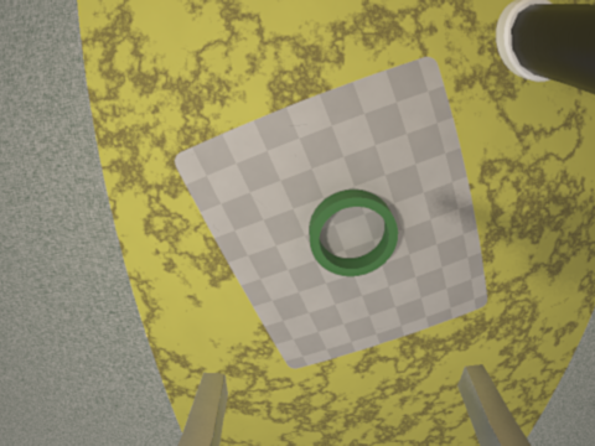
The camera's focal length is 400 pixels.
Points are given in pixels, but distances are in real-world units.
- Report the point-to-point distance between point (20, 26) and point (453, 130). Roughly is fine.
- 150 centimetres
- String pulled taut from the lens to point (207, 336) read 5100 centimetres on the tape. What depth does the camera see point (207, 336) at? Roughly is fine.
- It looks closer to 52 centimetres, so I'd double-check that 5100 centimetres.
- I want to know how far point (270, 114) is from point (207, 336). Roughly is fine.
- 31 centimetres
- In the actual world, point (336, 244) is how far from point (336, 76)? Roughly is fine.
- 19 centimetres
